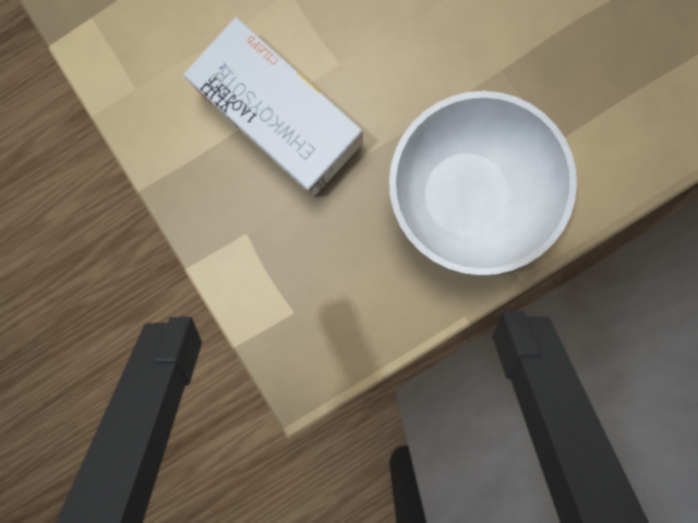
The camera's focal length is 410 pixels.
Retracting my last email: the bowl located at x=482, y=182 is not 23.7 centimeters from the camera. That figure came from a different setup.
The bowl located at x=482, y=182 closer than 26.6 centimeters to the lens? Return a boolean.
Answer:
true
